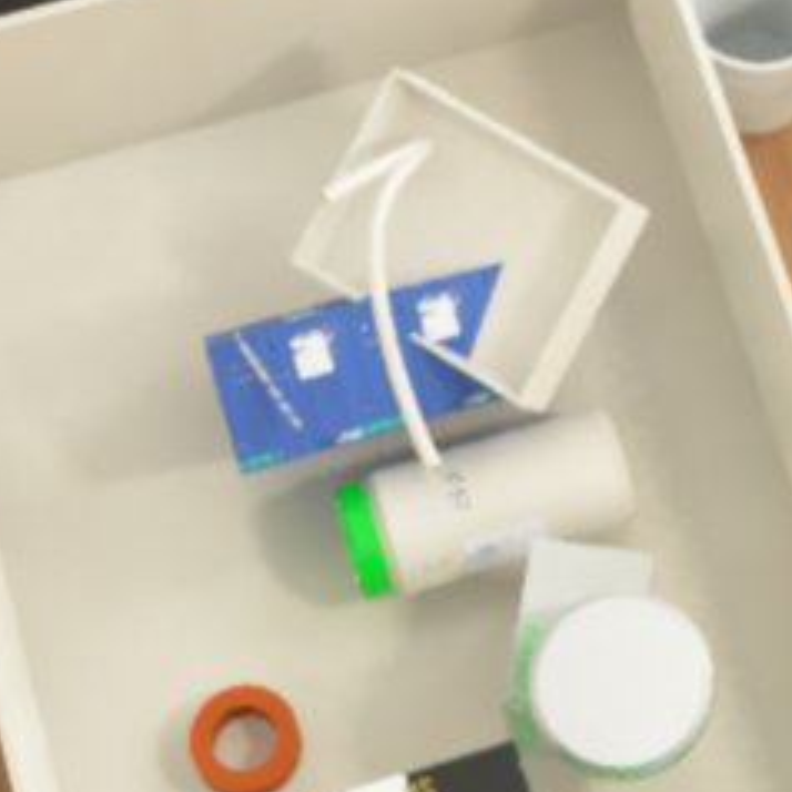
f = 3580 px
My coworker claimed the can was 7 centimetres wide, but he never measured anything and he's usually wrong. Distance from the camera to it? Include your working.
True span: about 8.6 cm
Edges: (555, 618), (687, 750)
Span in the image = sqrt((687 - 555)^2 + (750 - 618)^2) = 187 px
Distance = focal length * true span / span in the image = 3580 * 8.6 / 187 = 164.6 cm
